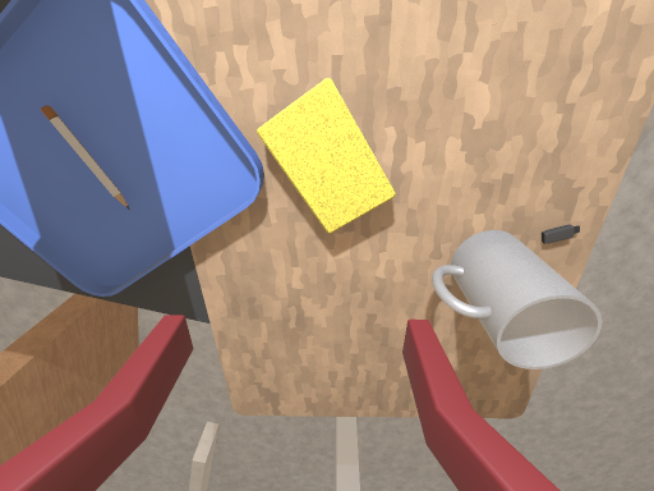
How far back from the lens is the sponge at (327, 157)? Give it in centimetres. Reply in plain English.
Roughly 26.7 centimeters from the viewpoint.
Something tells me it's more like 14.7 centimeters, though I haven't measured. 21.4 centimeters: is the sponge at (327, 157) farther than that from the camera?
yes
